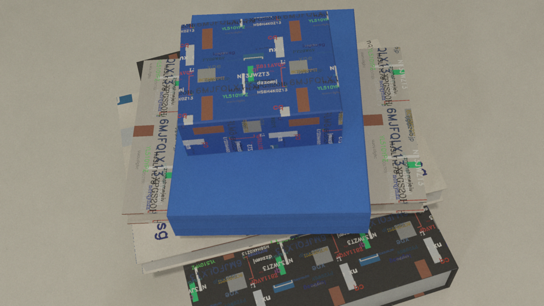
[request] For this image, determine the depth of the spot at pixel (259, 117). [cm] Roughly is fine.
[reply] approx. 31 cm
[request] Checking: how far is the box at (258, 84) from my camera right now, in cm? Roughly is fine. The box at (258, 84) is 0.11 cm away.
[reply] Roughly 33 cm. The 0.11 cm figure must have the wrong number or unit.
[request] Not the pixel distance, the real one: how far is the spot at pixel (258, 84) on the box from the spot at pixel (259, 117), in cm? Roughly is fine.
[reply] approx. 2 cm
